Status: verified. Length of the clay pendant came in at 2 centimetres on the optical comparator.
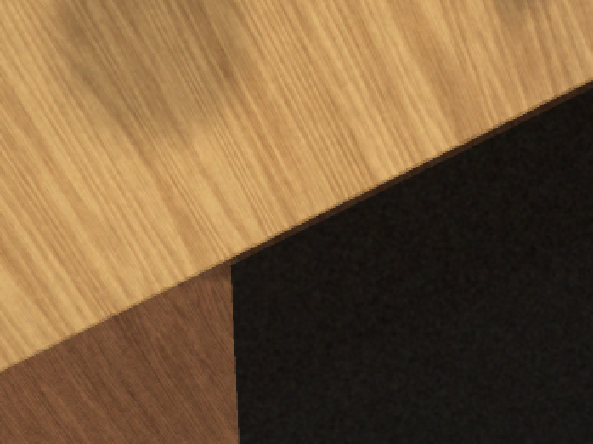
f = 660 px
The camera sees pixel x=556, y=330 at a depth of 57 centimetres.
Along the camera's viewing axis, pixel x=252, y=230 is 27 centimetres out.
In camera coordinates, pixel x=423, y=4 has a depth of 25 centimetres.
